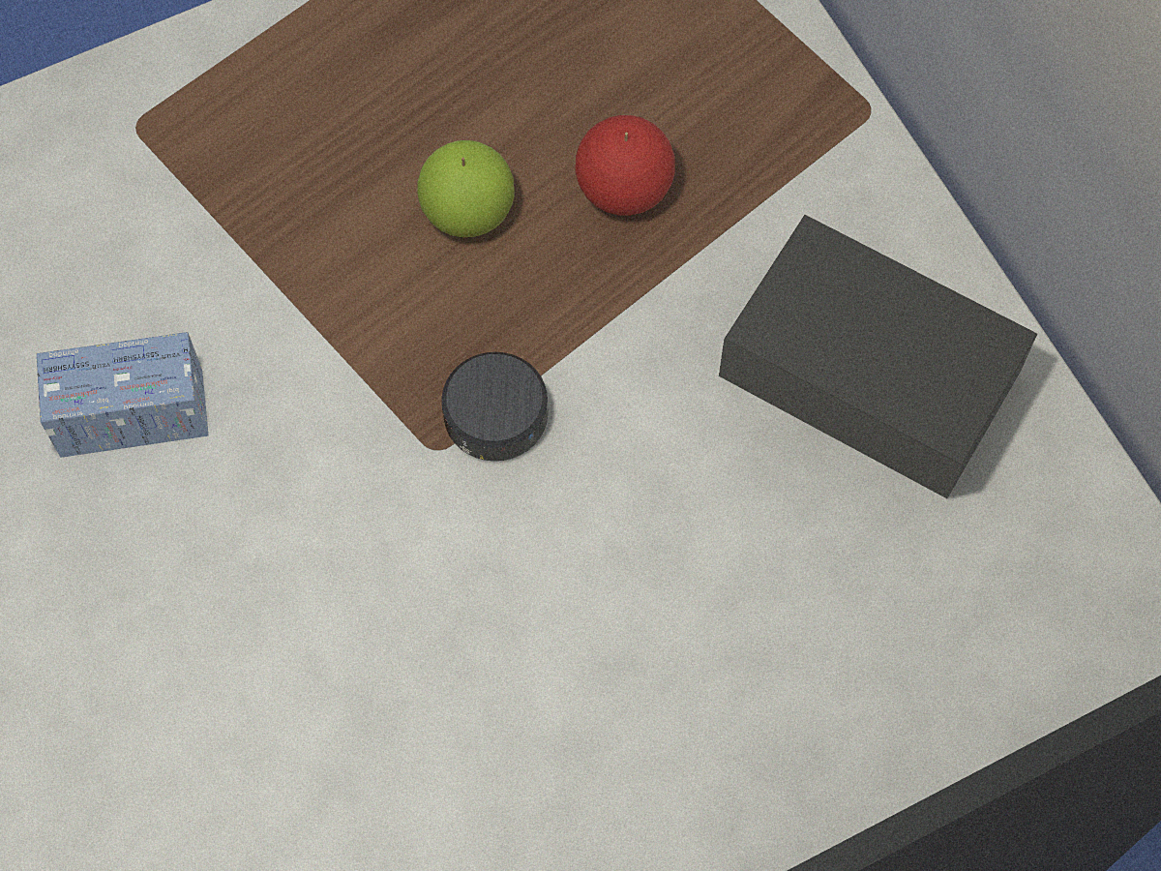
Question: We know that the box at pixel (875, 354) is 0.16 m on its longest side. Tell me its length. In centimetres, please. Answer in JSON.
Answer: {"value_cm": 16}

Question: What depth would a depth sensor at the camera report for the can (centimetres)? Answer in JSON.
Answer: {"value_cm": 122}

